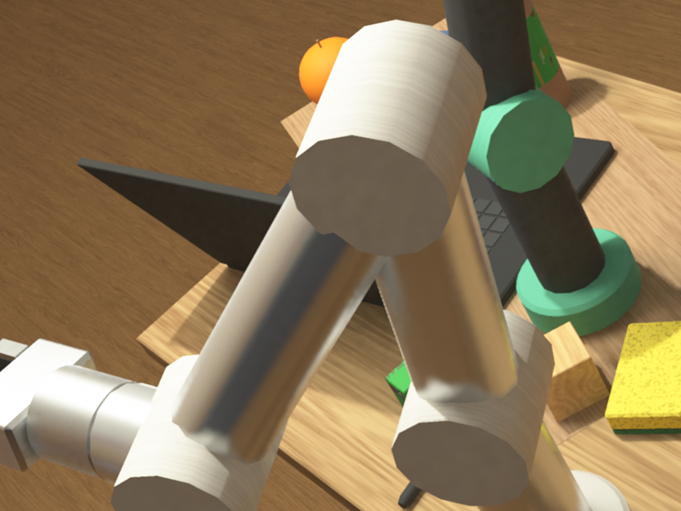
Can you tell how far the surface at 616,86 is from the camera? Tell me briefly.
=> It's 151 cm away.
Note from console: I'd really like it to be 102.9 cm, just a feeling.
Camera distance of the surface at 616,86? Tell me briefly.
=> Somewhere near 151 cm.
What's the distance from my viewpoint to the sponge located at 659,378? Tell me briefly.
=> Maybe 117.8 cm.
